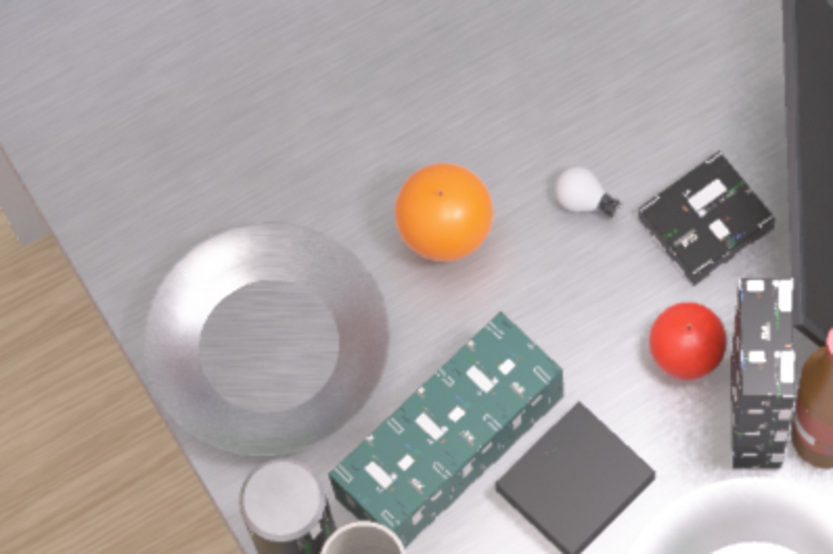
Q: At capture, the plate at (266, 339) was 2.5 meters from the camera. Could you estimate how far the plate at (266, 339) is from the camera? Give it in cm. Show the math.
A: Depth = 250.0 cm (as stated)
Answer: 250.0 cm
